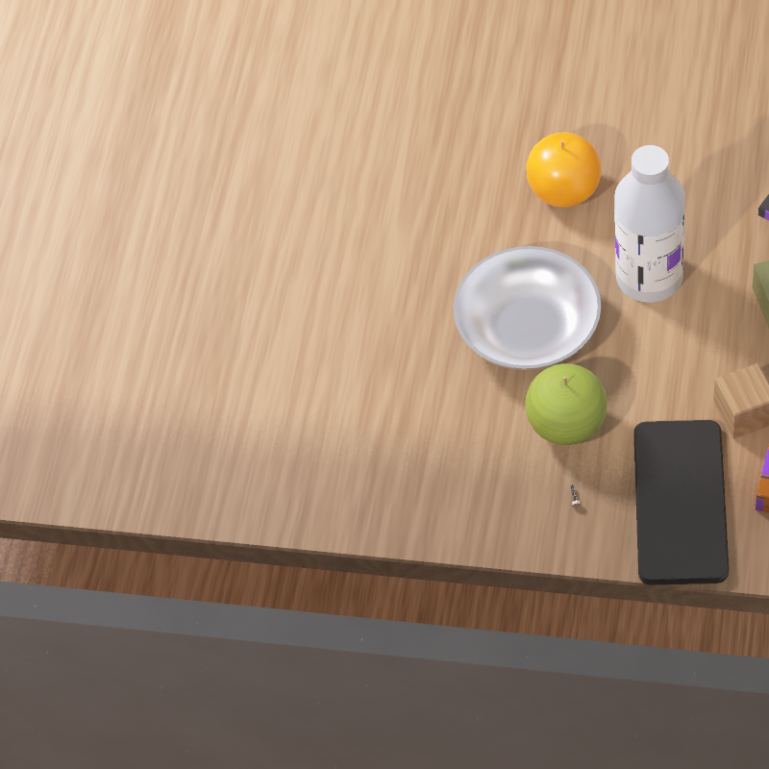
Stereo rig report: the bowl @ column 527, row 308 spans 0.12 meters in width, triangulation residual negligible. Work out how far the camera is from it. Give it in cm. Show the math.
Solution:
True size = 12.0 cm (your figure)
Opposite edges: (454, 308), (600, 308)
Size in the image = 600 - 454 = 146 px
Focal length: about 2410 px
Depth = focal length * true size / size in the image = 2410 * 12.0 / 146 = 198.1 cm
